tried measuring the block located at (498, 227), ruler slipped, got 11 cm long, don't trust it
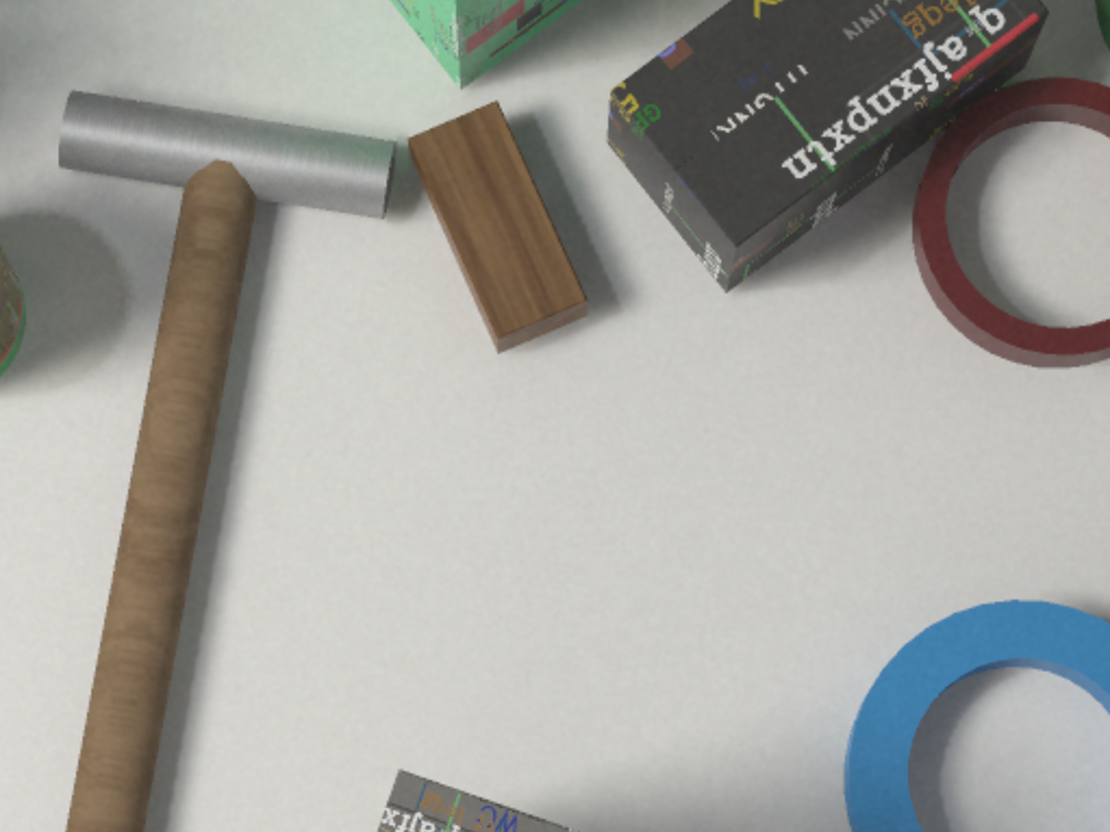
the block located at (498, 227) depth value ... 146 cm
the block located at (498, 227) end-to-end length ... 8 cm
